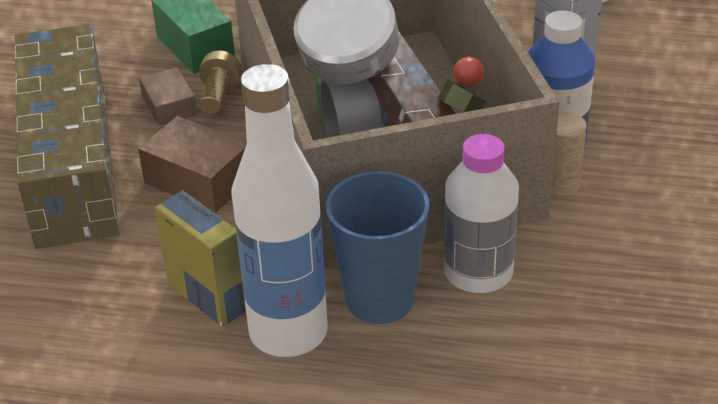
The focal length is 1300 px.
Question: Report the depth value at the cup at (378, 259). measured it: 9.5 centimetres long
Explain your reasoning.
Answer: Physical span = 9.5 cm (as stated)
Edges: (359, 319), (382, 171)
Span in the image = √((382 − 359)² + (319 − 171)²) = 150 px
Distance from the camera = focal length × physical span ÷ span in the image = 1300 × 9.5 ÷ 150 = 82.3 cm
